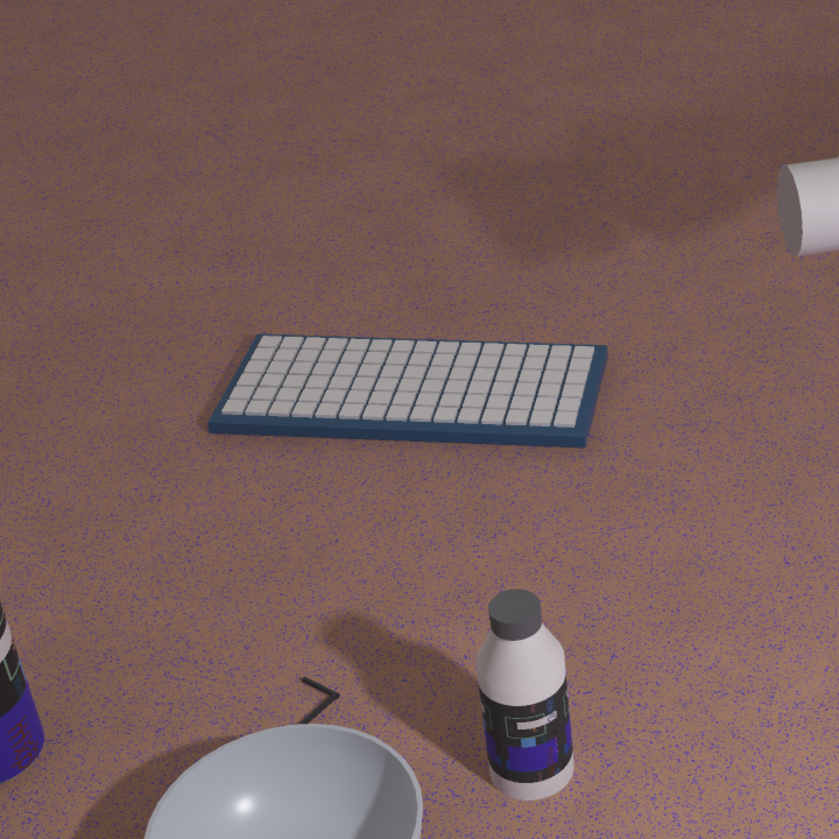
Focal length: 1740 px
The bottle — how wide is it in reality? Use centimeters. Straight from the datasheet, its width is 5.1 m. It looks closer to 5.1 centimeters, so I'd double-check that 5.1 m.
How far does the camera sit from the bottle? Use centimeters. 100.5 centimeters.
